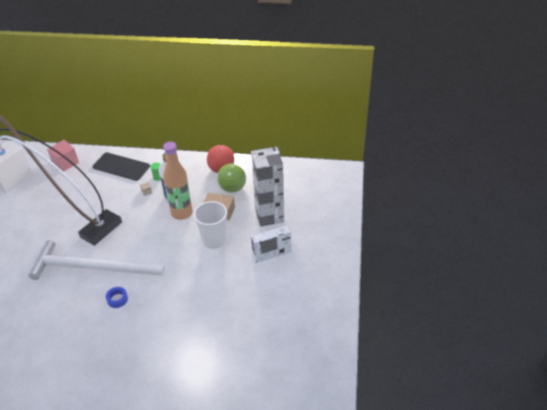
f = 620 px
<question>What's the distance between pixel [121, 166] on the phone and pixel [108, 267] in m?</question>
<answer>roughly 0.4 metres</answer>
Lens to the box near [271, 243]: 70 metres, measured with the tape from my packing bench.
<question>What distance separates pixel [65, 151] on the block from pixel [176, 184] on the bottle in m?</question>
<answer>roughly 0.43 metres</answer>
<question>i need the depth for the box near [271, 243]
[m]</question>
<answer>It looks closer to 1.53 metres, so I'd double-check that 70 metres.</answer>
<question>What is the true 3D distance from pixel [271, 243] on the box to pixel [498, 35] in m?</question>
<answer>roughly 2.76 metres</answer>
